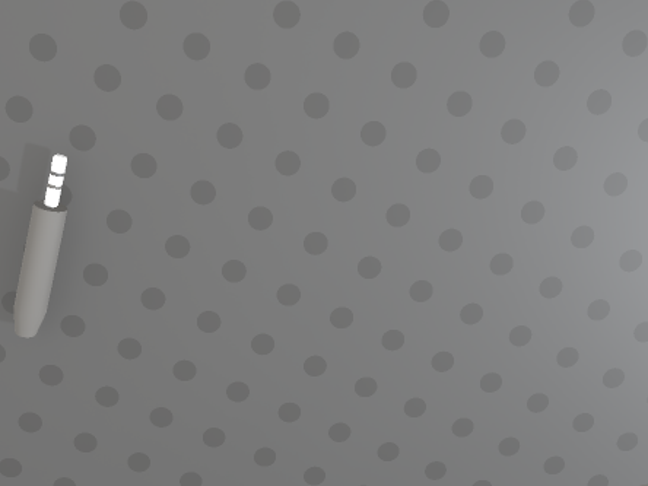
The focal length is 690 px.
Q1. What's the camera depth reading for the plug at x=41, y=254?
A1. about 18 centimetres

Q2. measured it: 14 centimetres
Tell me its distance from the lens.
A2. 14 centimetres

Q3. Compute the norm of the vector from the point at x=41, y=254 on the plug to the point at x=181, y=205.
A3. about 3 centimetres

